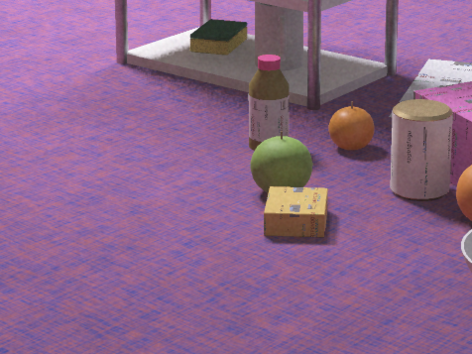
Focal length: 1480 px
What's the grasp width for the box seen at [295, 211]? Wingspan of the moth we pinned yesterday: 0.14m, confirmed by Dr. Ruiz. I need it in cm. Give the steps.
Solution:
Depth: about 169.8 cm
Endpoints: (265, 211), (326, 212)
Size in the image = sqrt((326 - 265)^2 + (212 - 211)^2) = 61 px
True size = depth * size in the image / focal length = 169.8 * 61 / 1480 = 7.0 cm
